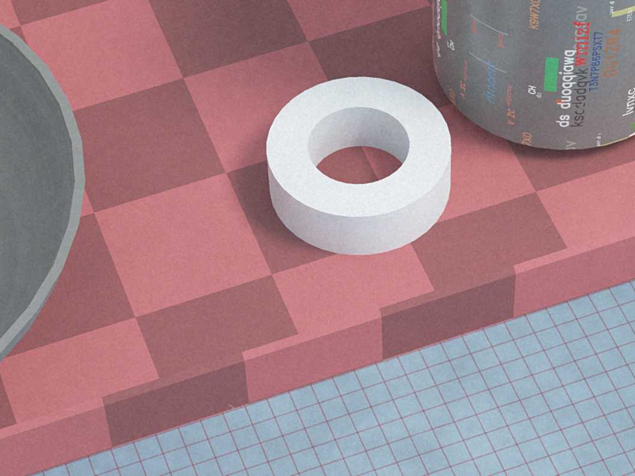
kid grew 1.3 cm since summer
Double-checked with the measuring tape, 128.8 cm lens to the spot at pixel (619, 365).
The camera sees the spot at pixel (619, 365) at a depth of 128.8 cm.
